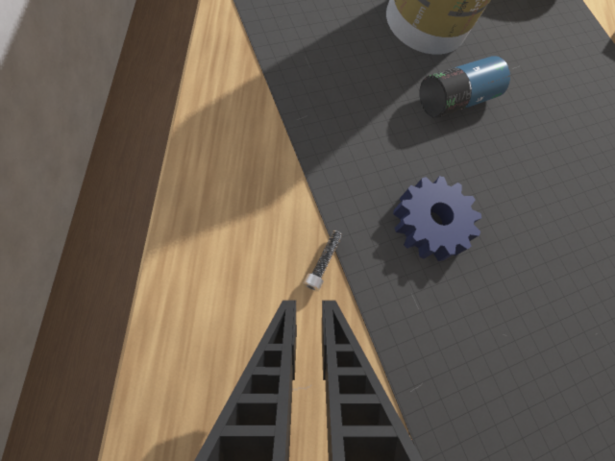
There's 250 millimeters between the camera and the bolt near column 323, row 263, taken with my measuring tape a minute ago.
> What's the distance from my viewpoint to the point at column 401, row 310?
256 millimeters
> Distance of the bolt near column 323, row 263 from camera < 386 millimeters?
Yes
